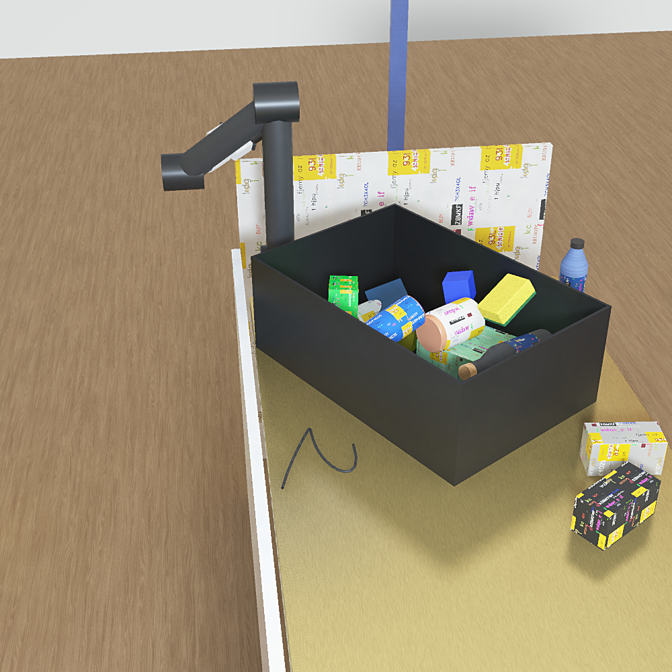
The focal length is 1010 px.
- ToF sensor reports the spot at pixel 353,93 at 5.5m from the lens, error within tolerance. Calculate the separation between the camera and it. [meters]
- 5.5m
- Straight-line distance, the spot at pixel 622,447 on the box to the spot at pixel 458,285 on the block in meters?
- 0.47m
